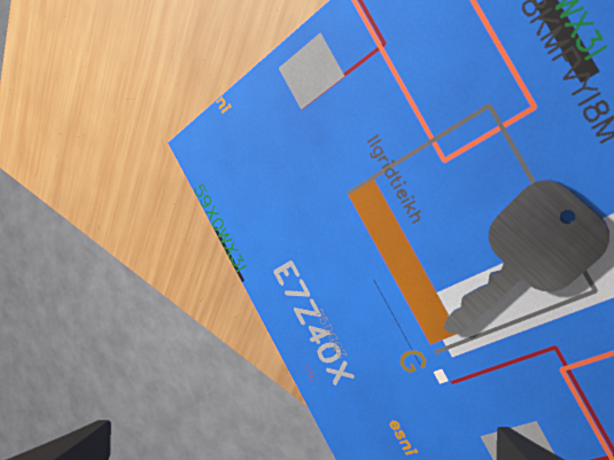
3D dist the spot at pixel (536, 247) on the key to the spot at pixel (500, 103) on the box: 4.2 cm
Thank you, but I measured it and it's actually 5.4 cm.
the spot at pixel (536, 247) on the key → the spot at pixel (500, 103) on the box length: 5.4 cm
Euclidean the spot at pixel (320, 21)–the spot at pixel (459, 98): 6.8 cm
